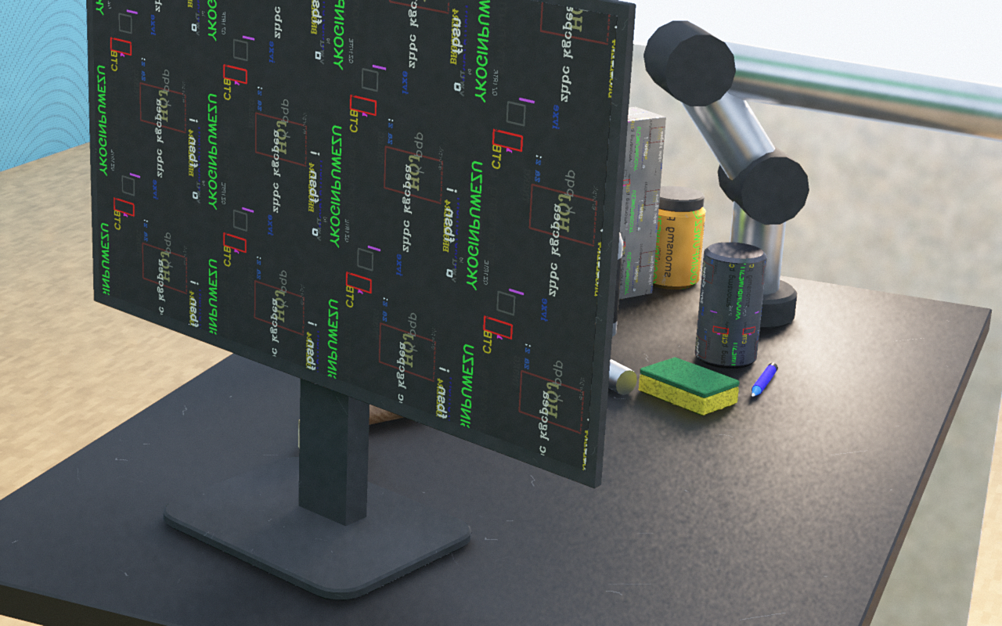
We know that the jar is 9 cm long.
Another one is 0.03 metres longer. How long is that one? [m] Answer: 0.12 metres
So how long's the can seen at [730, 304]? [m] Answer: 0.1 metres
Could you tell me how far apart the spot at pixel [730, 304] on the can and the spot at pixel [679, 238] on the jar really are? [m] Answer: 0.19 metres
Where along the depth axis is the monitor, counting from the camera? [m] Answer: 1.04 metres
